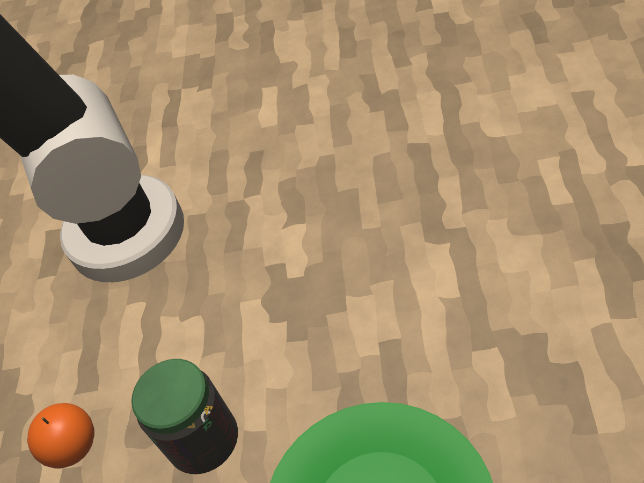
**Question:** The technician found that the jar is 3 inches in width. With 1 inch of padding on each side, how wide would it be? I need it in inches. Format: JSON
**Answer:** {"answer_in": 5}

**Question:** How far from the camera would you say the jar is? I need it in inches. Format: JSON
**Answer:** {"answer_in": 28}

